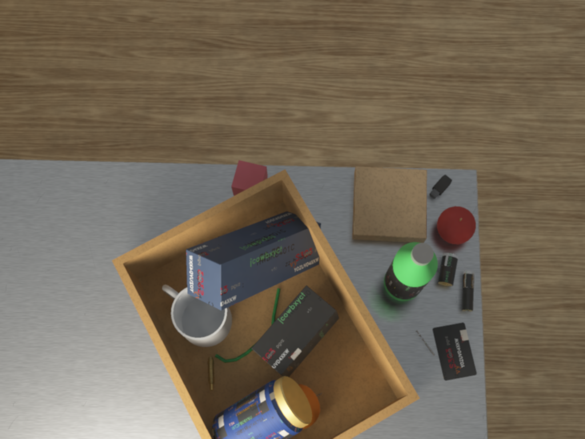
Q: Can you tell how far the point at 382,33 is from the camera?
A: 226.2 centimetres.
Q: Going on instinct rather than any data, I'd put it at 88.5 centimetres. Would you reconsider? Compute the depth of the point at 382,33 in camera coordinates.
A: 226.2 centimetres.
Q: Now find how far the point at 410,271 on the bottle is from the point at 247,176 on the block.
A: 33 centimetres.
